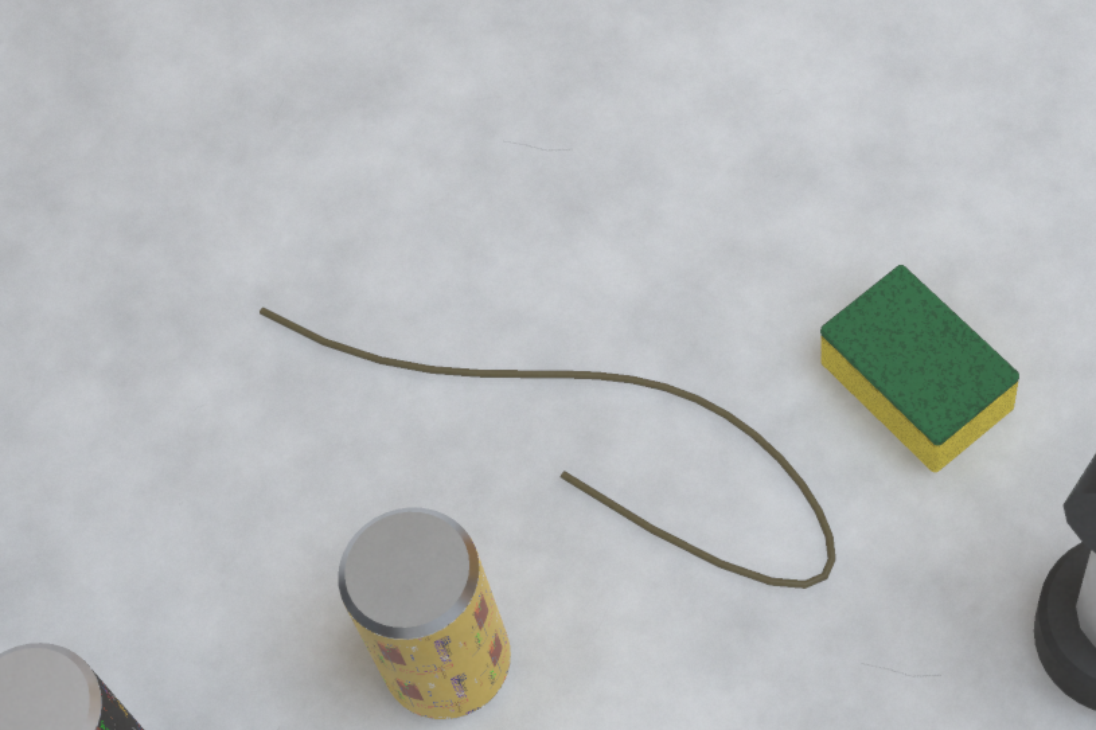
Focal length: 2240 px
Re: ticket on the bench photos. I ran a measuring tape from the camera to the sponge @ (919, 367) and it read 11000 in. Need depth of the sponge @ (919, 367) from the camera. About 45.5 in, going by the photo. Is 11000 in a typo?
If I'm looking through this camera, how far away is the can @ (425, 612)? About 40.4 in.
